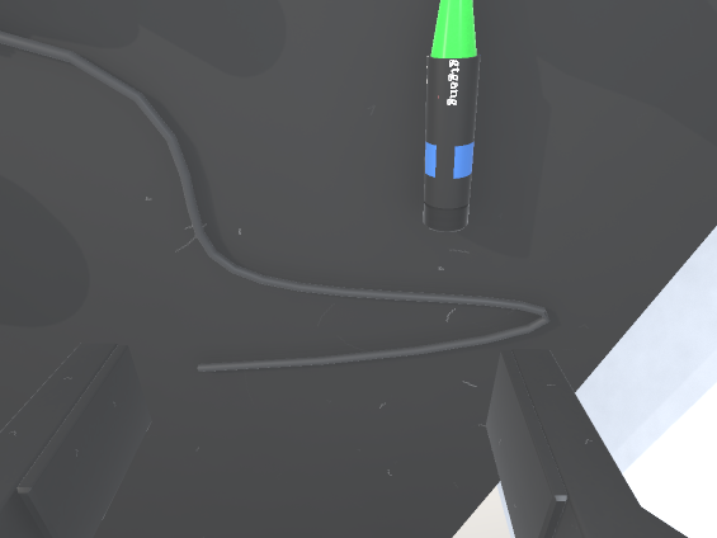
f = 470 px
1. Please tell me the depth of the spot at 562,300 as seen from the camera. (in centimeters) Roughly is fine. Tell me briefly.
That's 22 centimeters.
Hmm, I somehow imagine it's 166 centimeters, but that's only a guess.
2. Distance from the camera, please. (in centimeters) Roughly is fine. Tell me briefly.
Close to 22 centimeters.
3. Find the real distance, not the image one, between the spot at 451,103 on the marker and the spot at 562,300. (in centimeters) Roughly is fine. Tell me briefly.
Just about 12 centimeters.
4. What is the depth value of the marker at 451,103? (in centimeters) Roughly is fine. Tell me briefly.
The camera is 16 centimeters from the marker at 451,103.
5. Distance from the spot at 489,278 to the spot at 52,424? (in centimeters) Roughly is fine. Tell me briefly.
That's roughly 18 centimeters.
